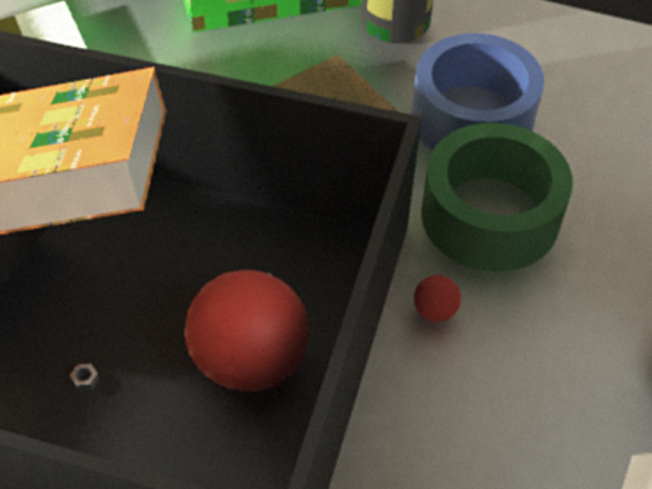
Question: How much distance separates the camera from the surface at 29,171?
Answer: 58cm

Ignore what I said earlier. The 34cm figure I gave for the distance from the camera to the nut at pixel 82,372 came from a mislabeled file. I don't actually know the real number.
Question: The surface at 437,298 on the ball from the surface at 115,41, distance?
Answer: 40cm

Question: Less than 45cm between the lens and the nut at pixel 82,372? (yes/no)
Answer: no

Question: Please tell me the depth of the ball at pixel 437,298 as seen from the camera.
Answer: 71cm

